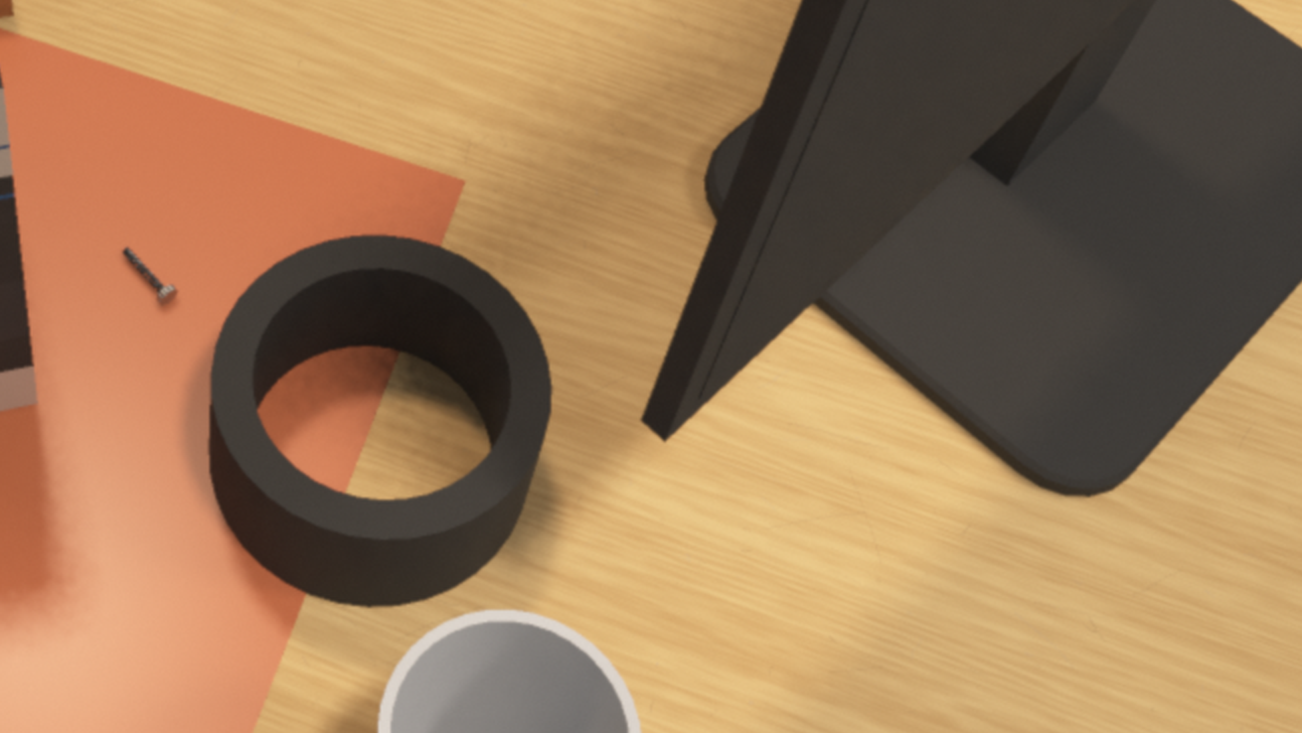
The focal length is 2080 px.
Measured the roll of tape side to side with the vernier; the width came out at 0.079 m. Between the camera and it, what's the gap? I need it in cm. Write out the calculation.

Physical span = 7.9 cm (your figure)
Endpoints: (210, 420), (548, 420)
Apparent span = 548 - 210 = 338 px
Distance from the camera = focal length * physical span / apparent span = 2080 * 7.9 / 338 = 48.6 cm
